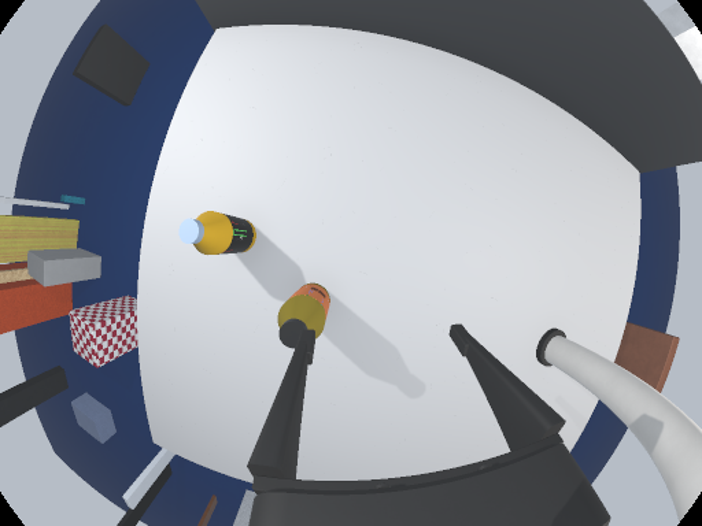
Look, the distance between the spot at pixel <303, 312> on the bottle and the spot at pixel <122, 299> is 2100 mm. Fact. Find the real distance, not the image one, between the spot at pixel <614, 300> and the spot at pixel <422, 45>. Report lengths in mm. 1006
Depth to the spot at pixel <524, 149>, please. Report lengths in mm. 522
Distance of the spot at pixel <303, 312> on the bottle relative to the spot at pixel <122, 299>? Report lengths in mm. 2100
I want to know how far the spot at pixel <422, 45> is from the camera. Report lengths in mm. 498
